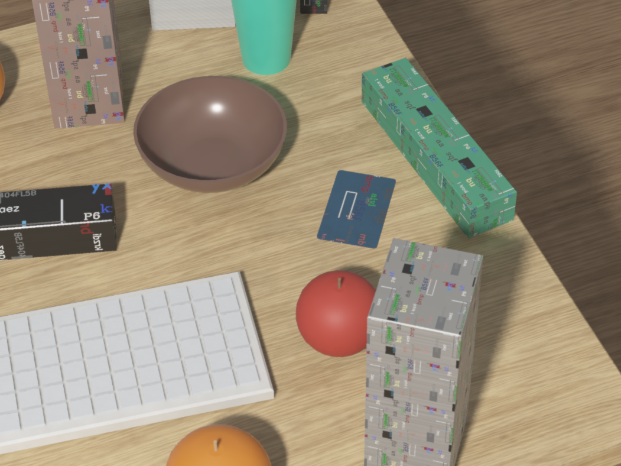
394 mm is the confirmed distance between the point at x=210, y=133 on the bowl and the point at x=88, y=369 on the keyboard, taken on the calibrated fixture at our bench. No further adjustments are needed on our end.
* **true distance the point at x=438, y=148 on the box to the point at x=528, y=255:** 168 mm
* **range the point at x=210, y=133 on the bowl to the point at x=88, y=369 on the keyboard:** 394 mm
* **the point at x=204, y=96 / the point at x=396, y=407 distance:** 594 mm
